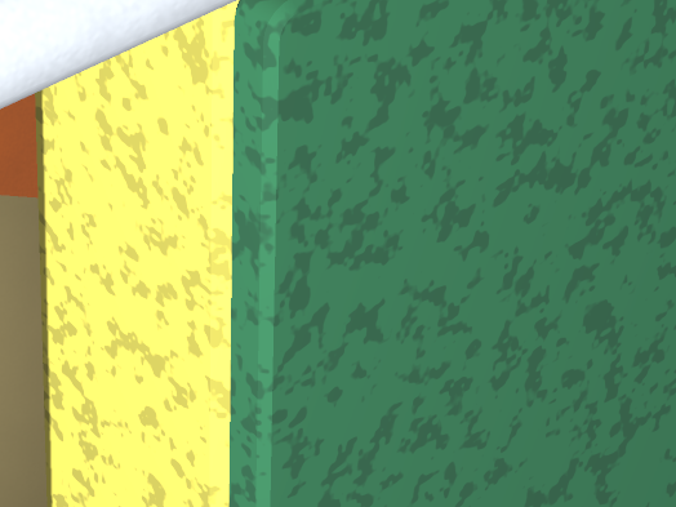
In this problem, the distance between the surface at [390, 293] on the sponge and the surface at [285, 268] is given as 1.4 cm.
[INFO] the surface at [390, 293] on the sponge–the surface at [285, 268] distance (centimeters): 1.4
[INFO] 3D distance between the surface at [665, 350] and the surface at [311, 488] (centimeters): 4.4
